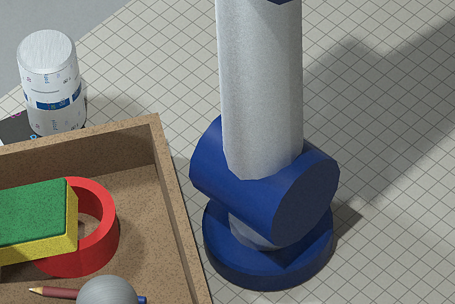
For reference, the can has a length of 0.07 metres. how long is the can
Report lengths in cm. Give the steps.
Physical size ≈ 7.0 cm (given)
Answer: 7.0 cm
